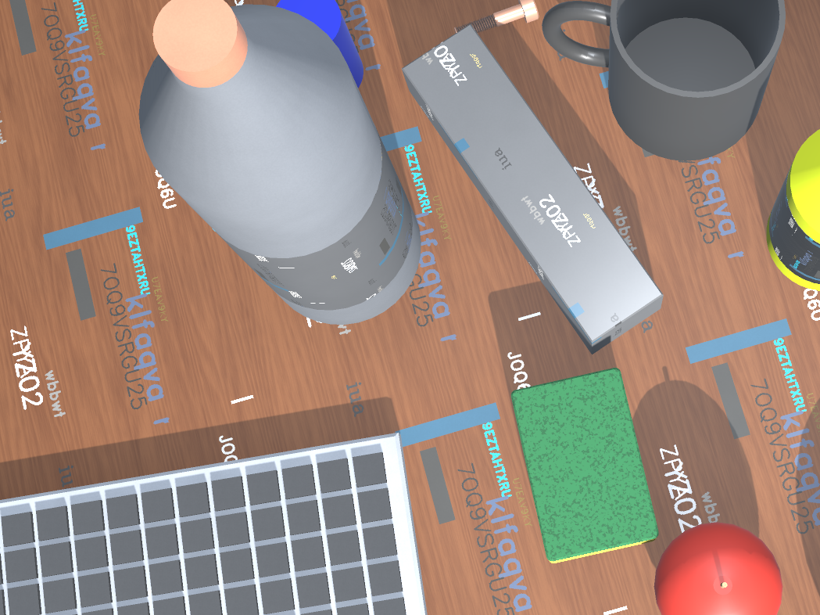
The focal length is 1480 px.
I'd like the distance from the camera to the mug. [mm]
I'd estimate 828 millimeters.
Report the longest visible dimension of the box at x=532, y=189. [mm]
186 millimeters.
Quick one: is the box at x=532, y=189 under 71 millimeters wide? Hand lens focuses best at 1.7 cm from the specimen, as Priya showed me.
yes
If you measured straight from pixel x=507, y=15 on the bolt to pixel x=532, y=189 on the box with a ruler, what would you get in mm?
Looks like 114 millimeters.
